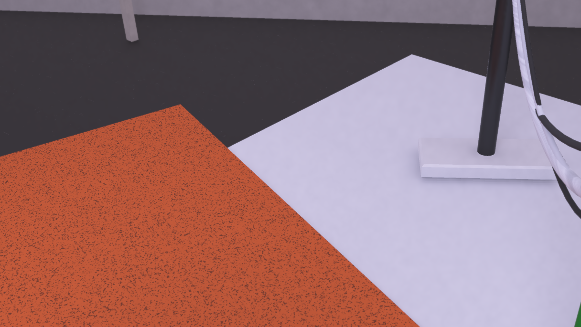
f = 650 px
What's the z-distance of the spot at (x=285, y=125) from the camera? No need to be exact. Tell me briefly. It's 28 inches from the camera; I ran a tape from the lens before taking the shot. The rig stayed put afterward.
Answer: According to the information above, 28 inches.
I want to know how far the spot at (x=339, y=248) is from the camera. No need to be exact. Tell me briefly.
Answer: 21 inches from the camera.
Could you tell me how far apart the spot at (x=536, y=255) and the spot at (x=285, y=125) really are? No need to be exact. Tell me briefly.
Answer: I get 12 inches.
